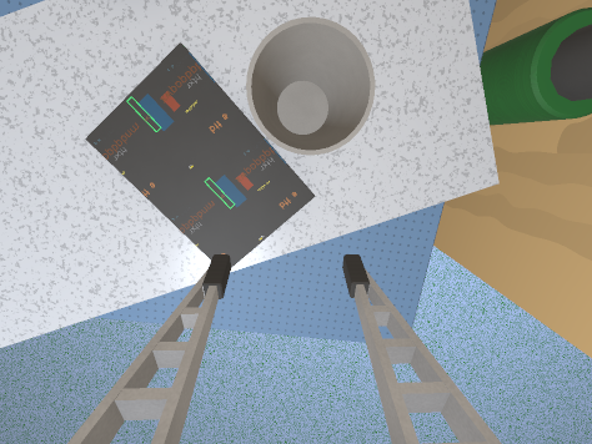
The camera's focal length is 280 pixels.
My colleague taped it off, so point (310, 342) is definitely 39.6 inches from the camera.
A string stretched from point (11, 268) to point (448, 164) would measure 13.7 inches.
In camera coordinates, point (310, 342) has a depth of 39.6 inches.
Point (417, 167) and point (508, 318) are 43.1 inches apart.
